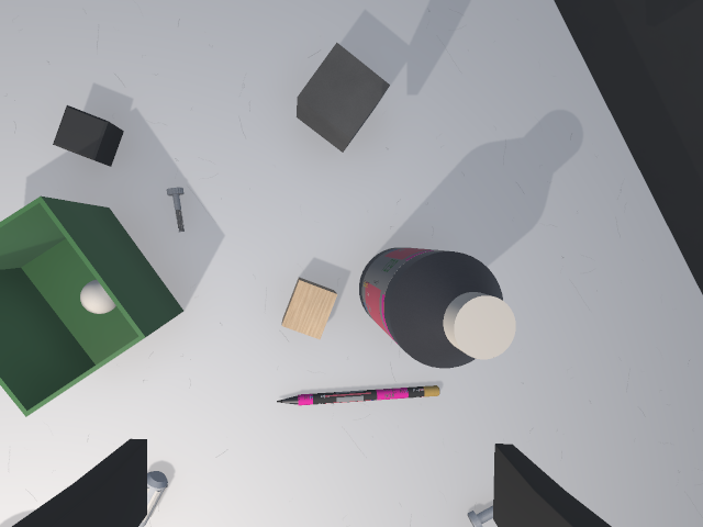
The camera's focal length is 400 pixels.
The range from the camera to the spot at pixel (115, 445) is 31 cm.
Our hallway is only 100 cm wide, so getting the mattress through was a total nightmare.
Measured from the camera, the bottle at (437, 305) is 21 cm away.
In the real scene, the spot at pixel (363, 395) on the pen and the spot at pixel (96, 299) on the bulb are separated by 21 cm, point to point.
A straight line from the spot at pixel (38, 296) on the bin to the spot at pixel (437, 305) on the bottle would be 29 cm long.
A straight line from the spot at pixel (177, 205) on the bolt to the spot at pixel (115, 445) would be 20 cm long.
